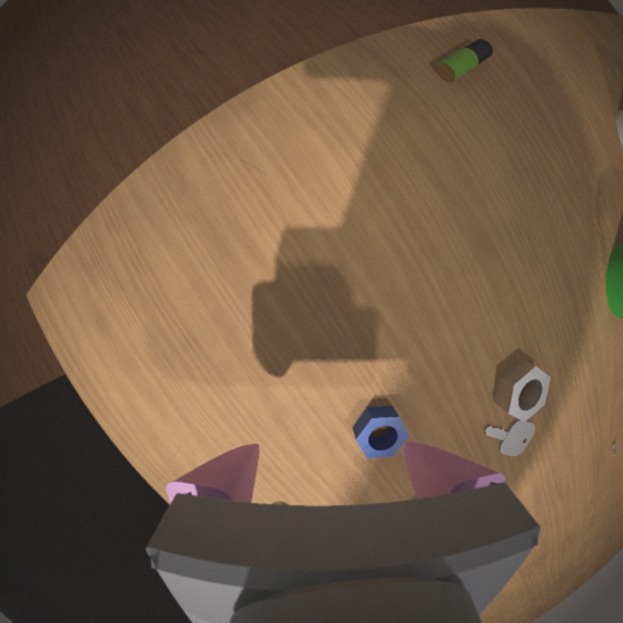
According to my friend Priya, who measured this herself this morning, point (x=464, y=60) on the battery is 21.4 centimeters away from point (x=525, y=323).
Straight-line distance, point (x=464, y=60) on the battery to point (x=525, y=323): 21.4 centimeters.
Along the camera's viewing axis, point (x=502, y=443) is 20.9 centimeters out.
